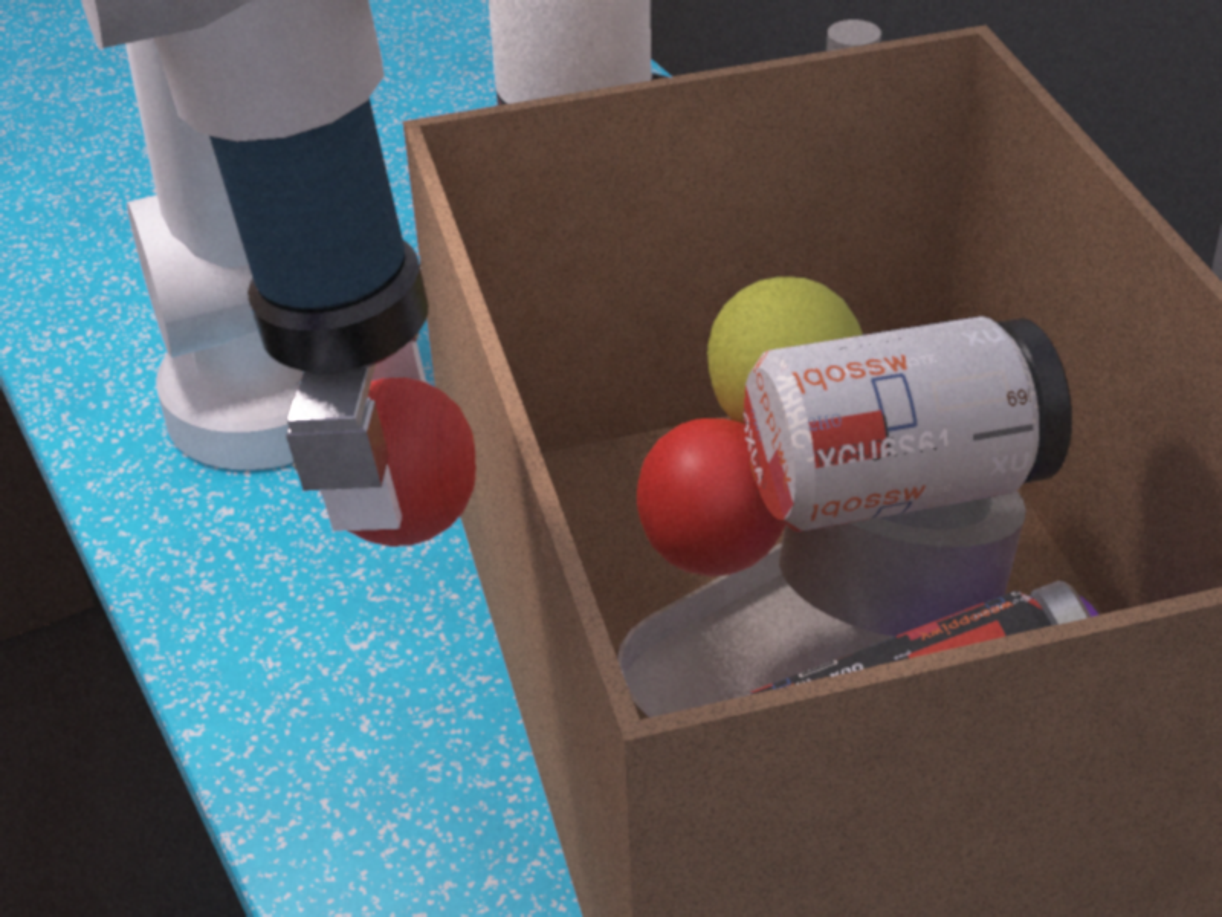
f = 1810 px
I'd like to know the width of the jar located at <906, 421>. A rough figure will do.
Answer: About 3 inches.
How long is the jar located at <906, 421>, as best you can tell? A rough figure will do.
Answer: About 5 inches.
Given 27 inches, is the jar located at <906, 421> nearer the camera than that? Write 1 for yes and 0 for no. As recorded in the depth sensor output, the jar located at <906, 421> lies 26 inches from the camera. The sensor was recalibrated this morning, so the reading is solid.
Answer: 1.
